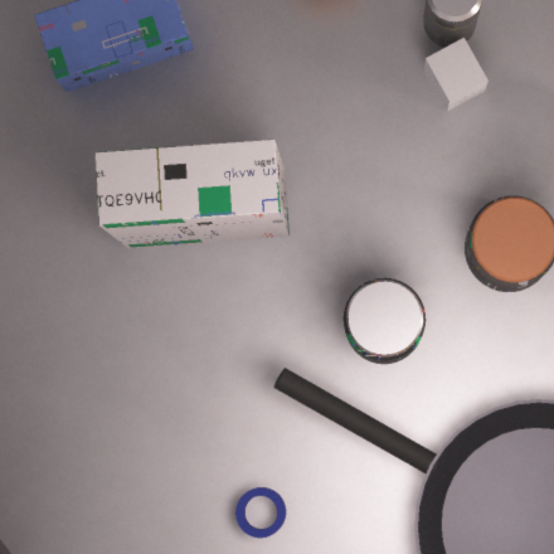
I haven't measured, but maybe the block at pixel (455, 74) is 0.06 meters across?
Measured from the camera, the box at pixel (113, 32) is 1.92 meters away.
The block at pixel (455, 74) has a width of 0.05 meters.
